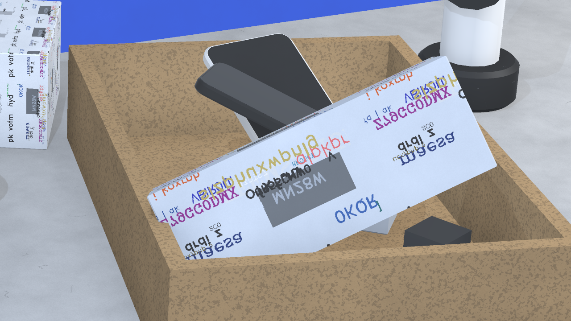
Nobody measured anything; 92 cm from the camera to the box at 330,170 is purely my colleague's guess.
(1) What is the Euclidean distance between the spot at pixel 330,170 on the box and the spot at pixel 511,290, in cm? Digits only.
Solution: 13.3
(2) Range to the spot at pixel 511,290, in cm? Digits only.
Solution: 117.3
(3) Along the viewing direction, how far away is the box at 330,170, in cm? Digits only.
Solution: 116.8
